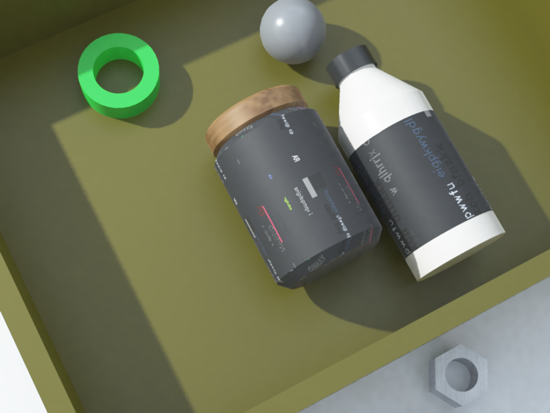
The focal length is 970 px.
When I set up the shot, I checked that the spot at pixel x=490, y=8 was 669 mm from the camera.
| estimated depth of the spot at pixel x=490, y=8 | 669 mm |
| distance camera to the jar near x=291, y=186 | 550 mm |
